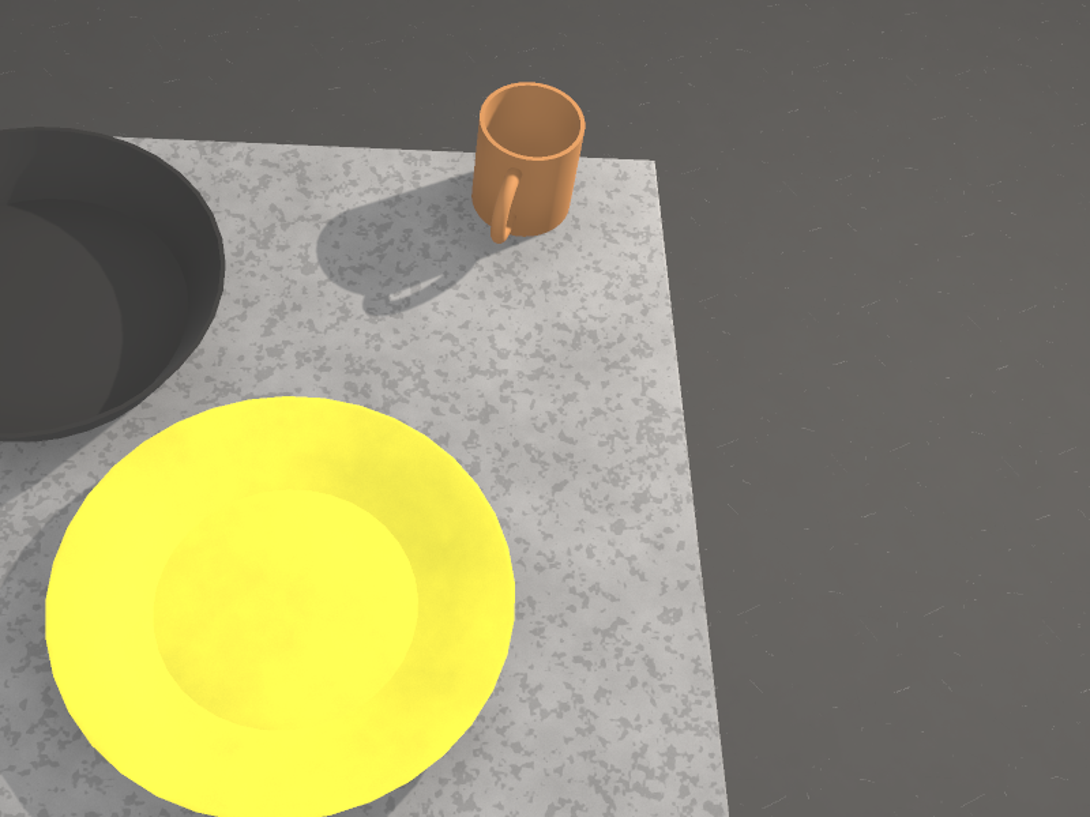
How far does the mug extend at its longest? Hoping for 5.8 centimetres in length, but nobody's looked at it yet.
10.3 centimetres
